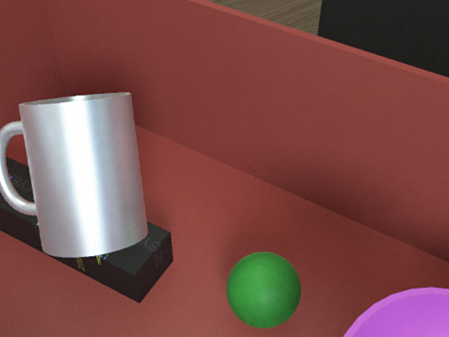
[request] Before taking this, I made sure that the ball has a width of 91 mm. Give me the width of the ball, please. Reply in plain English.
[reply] Measured across, the ball comes to 91 mm.
